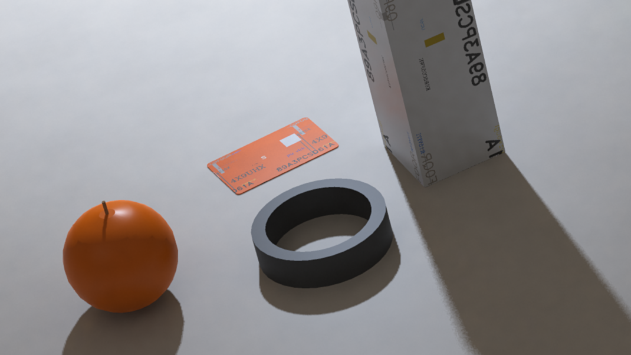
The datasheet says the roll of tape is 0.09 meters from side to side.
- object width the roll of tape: 0.09 meters
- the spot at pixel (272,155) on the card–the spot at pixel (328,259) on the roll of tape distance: 0.17 meters
